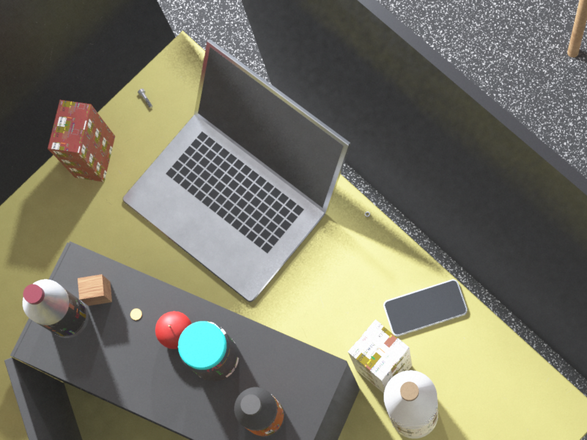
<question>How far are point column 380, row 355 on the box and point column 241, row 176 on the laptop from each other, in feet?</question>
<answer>1.7ft.</answer>
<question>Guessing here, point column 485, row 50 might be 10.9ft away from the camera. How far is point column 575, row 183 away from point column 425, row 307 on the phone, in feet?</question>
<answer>1.7ft.</answer>
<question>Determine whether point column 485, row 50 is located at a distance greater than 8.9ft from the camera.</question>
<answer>Yes.</answer>
